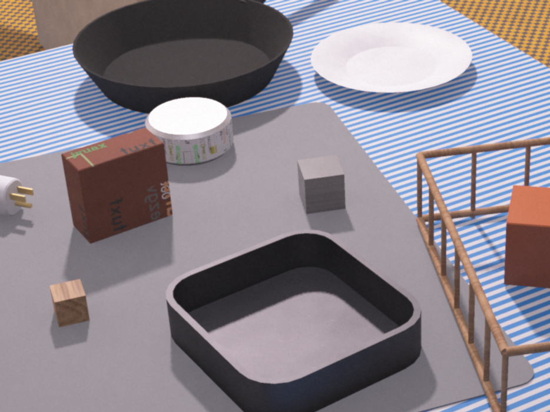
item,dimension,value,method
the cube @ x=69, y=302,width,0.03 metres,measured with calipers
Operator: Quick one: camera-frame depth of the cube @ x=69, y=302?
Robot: That's 1.241 metres.
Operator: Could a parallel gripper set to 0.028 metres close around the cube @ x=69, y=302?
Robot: No
